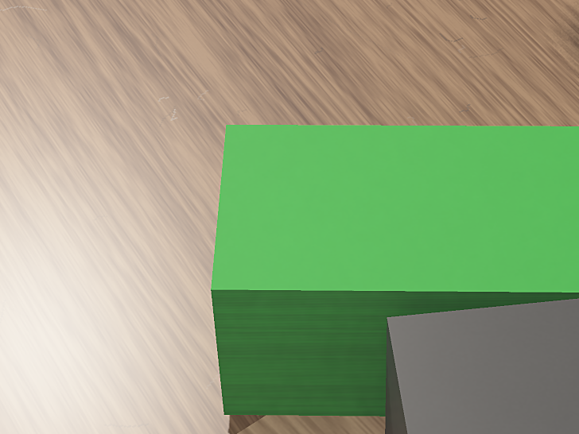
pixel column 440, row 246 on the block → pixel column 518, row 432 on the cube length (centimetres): 4.5
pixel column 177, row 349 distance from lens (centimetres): 34.8
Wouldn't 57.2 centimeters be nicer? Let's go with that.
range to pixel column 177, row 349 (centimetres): 34.8
